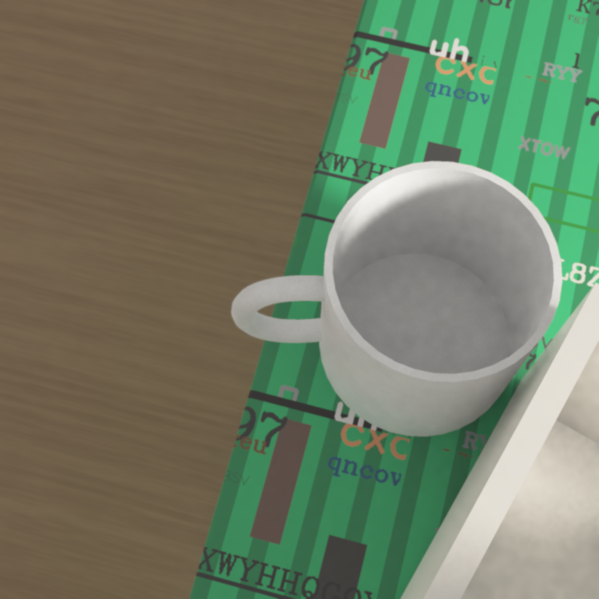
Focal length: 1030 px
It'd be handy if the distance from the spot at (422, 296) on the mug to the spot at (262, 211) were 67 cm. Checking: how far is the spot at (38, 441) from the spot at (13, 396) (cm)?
6 cm.
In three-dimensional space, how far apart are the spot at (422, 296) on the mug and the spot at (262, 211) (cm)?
76.2 cm.
